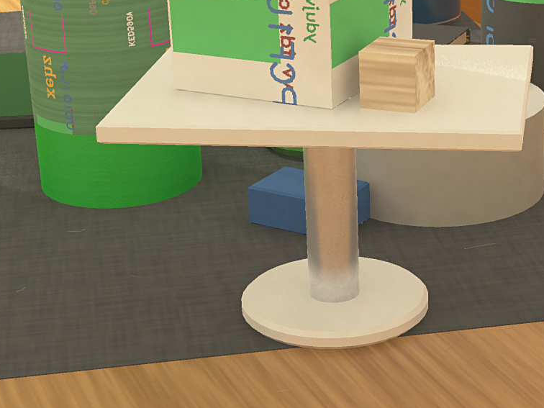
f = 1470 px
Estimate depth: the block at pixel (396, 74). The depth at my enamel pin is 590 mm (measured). 557 mm
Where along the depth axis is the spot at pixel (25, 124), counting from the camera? 892 mm
